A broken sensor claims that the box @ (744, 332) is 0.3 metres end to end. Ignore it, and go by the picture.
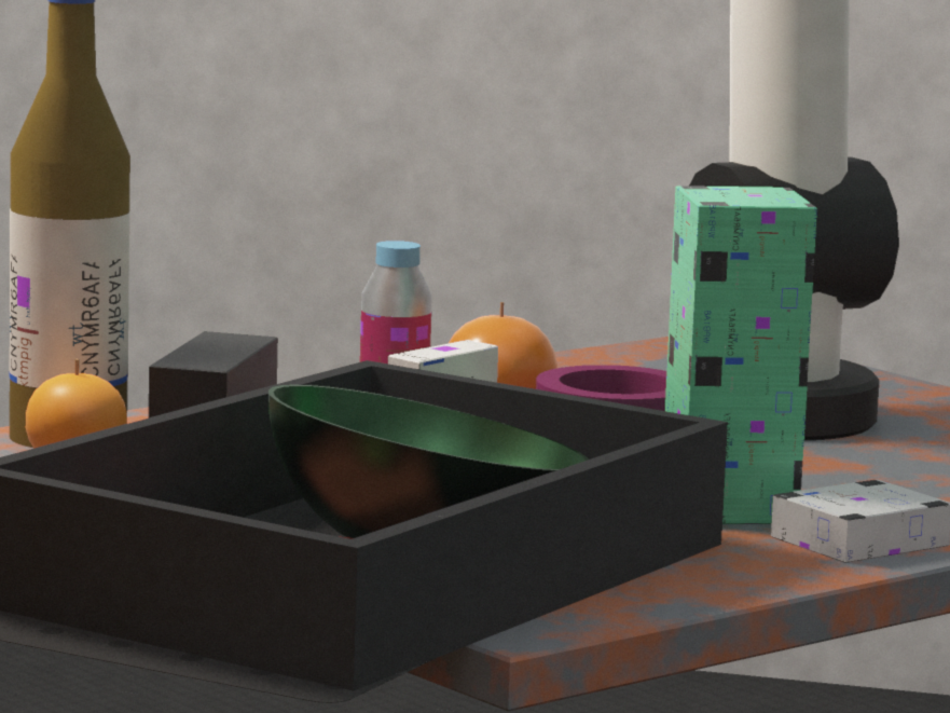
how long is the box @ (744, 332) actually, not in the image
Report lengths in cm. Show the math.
Distance ≈ 216.8 cm
Edge pixels: (731, 524), (746, 186)
Apparent size = √((746 - 731)² + (524 - 186)²) = 338 px
Focal length ≈ 3560 px
Physical size = distance × apparent size / focal length = 216.8 × 338 / 3560 = 20.6 cm
